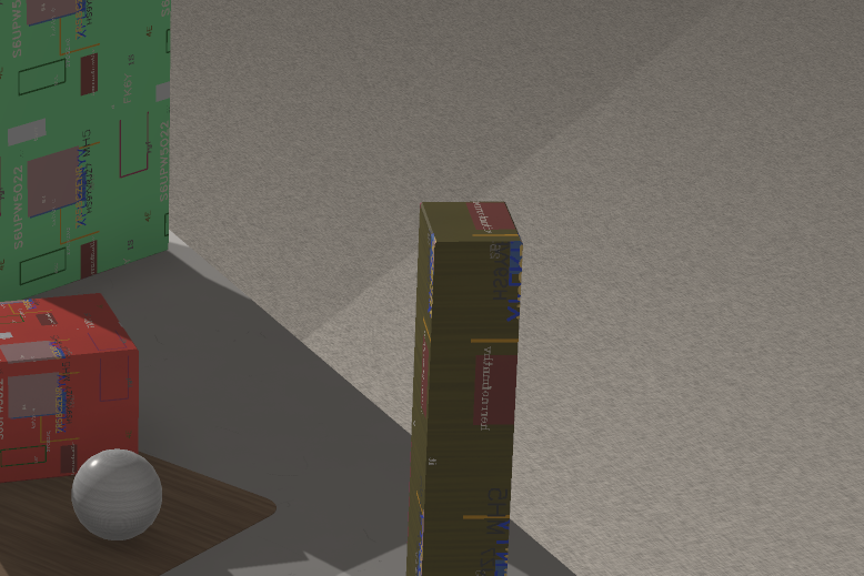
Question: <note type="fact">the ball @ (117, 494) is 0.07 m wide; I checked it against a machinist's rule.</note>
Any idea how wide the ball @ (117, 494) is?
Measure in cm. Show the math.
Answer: True size ≈ 7.0 cm (given)
No estimate is needed, so the answer is 7.0 cm.
